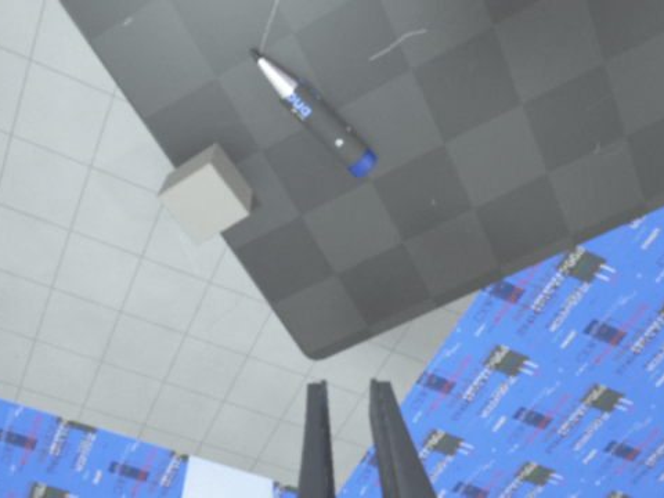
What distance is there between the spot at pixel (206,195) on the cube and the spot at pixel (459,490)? Somewhere around 143.4 cm.
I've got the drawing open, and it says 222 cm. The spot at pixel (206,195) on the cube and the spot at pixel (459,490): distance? It comes to 222 cm.
